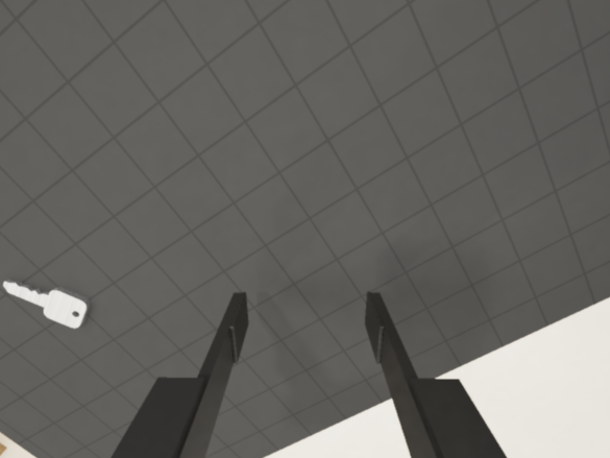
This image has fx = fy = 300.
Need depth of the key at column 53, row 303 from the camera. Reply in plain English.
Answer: Seen from the camera, the key at column 53, row 303 lies at a depth of 155 mm.
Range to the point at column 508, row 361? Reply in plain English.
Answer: Along the camera's viewing axis, the point at column 508, row 361 is 1293 mm out.
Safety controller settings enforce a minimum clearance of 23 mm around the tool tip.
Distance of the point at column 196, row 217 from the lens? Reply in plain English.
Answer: Along the camera's viewing axis, the point at column 196, row 217 is 146 mm out.
